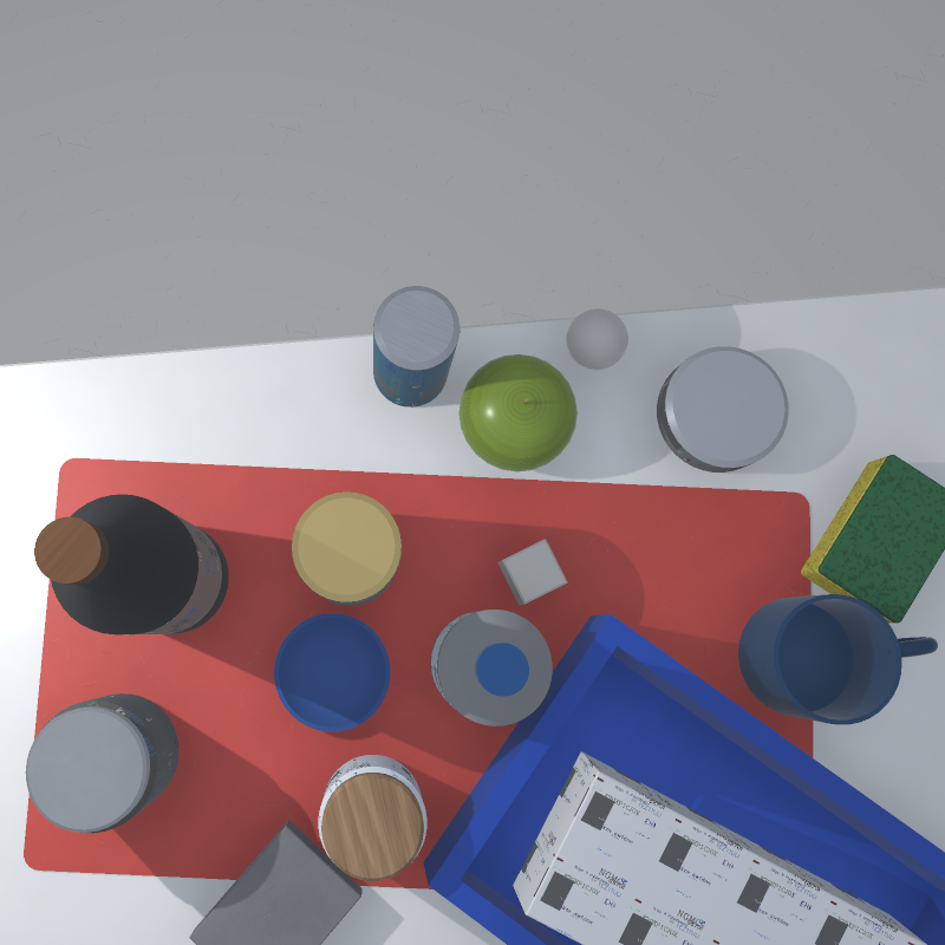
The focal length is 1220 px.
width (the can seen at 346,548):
6.5 centimetres.
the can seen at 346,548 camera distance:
73.2 centimetres.
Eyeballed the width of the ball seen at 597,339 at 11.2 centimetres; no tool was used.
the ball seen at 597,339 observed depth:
83.9 centimetres.
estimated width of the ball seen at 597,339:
4.1 centimetres.
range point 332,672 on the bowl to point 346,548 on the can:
14.1 centimetres.
